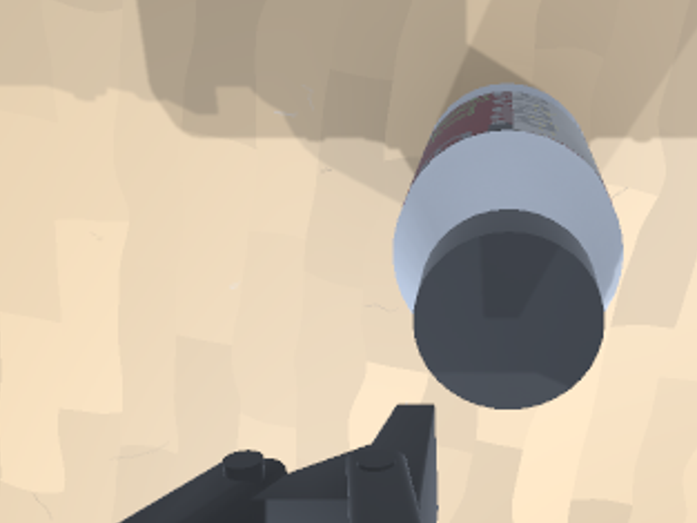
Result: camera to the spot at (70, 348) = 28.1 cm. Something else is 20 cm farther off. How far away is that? Going by the figure you gave, it's 48.1 cm.
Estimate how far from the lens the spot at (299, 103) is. Depth: 24.8 cm.
